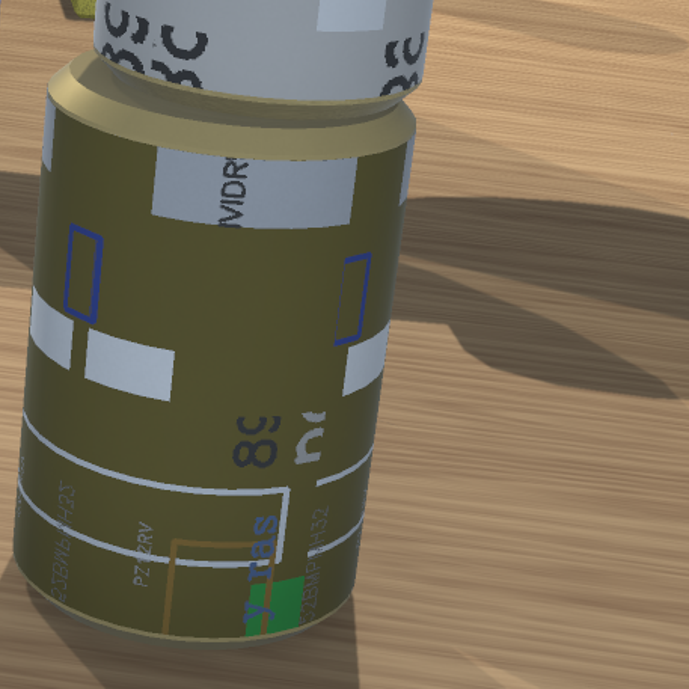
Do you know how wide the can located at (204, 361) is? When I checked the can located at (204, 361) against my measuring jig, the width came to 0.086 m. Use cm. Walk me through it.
Physical size: about 8.6 cm (your figure)
There's nothing to calculate: the width is 8.6 cm.
